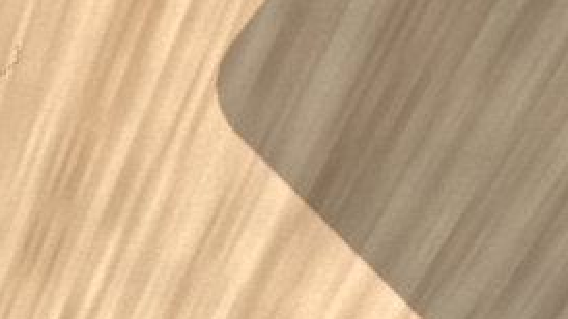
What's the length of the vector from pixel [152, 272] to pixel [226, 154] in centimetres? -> 3.4
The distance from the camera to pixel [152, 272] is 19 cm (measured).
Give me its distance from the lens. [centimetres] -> 19
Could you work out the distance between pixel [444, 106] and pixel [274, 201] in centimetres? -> 4.3
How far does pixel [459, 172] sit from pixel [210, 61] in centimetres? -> 5.7
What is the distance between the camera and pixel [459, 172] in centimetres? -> 17.5
